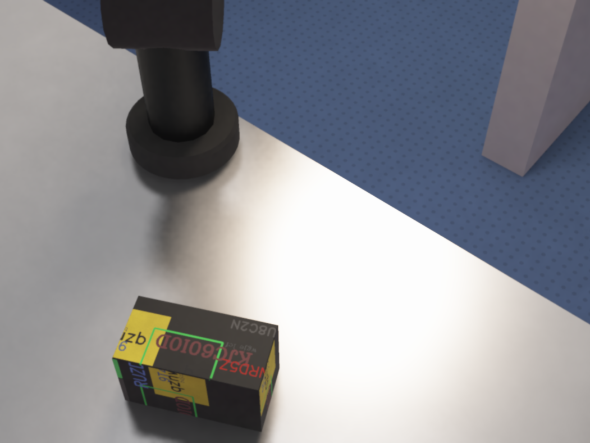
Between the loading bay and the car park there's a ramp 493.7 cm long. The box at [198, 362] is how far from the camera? ~74 cm
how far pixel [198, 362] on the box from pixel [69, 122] ~41.8 cm
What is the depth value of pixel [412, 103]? ~236.9 cm
